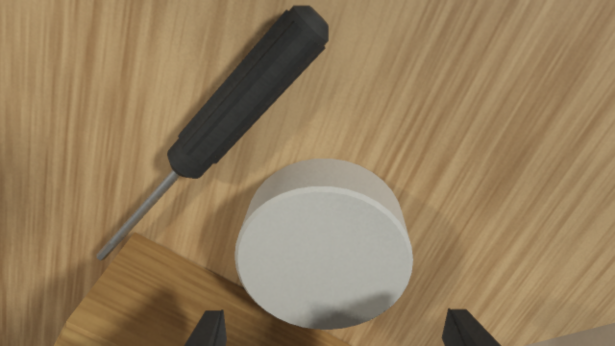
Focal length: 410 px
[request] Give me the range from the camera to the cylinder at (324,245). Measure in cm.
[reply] 13cm
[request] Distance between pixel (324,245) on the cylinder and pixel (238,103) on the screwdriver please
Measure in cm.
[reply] 5.1cm
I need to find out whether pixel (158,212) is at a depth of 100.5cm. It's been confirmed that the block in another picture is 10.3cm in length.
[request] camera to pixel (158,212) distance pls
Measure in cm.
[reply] 15.6cm
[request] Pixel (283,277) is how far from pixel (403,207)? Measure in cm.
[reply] 4.9cm
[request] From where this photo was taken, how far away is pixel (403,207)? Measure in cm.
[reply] 14.8cm
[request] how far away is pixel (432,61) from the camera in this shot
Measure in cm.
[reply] 12.5cm
